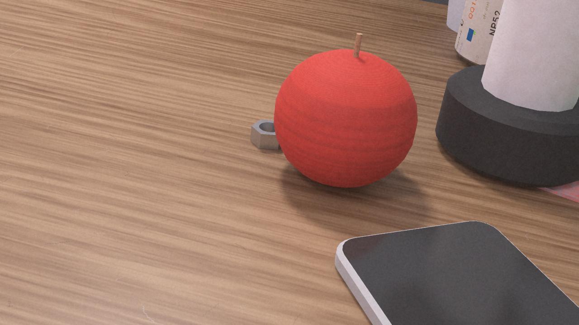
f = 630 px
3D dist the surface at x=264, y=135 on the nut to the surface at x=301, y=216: 5.9 centimeters
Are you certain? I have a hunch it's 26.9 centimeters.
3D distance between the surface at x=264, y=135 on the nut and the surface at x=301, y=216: 5.9 centimeters
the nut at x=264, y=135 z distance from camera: 31.1 centimeters
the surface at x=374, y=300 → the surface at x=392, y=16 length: 37.7 centimeters
